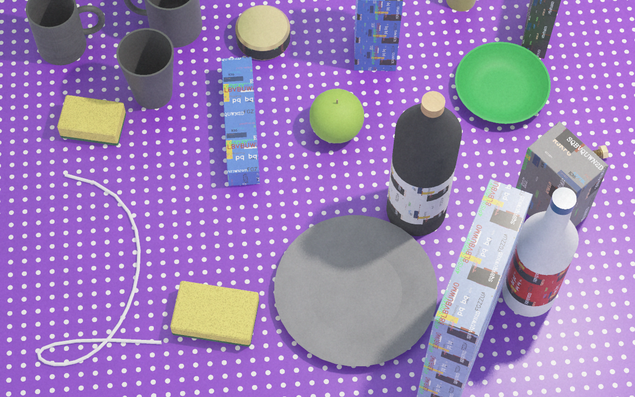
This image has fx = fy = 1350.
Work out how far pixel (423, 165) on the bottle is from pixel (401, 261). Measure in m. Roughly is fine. 0.2 m
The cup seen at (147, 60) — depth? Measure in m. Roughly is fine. 2 m
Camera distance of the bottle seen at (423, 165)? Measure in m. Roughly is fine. 1.8 m
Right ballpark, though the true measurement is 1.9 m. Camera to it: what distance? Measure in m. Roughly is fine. 1.9 m
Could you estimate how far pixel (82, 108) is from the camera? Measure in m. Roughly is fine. 2.2 m
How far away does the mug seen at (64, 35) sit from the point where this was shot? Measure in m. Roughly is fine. 2.2 m
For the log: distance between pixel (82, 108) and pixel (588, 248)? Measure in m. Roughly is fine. 0.8 m
